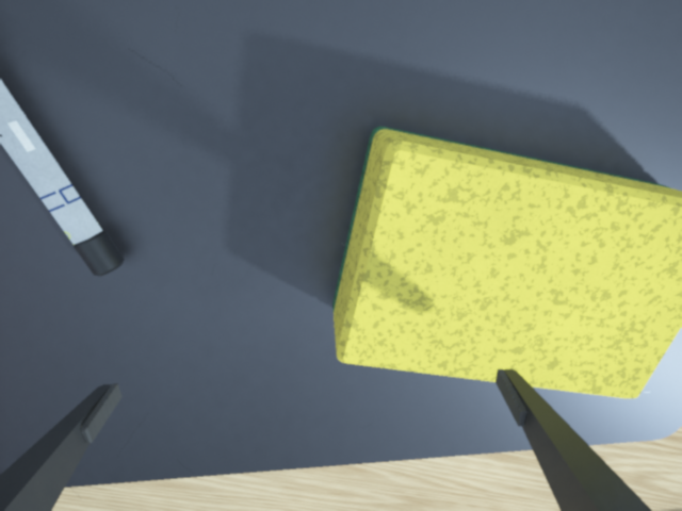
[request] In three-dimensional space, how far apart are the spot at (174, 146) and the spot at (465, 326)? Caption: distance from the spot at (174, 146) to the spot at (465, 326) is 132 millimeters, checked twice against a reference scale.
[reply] I'll go with the given 132 millimeters.
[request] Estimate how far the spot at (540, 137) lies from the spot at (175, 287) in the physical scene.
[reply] Straight line: 170 millimeters.
